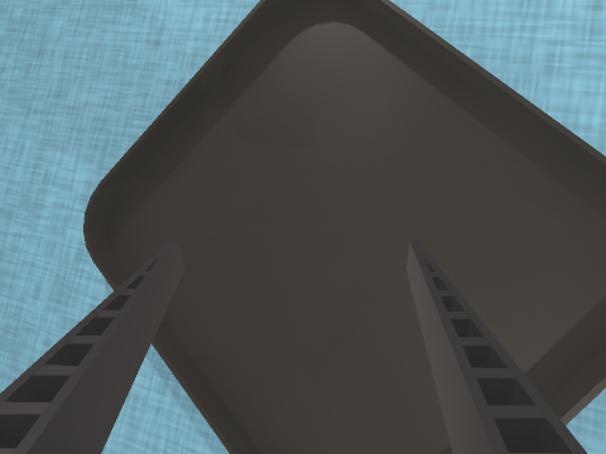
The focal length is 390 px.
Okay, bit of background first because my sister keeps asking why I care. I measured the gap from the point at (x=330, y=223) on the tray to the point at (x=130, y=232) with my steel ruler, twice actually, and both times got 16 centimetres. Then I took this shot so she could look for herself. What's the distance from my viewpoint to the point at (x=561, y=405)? 21 centimetres
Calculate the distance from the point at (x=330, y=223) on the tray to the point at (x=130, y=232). 16 centimetres
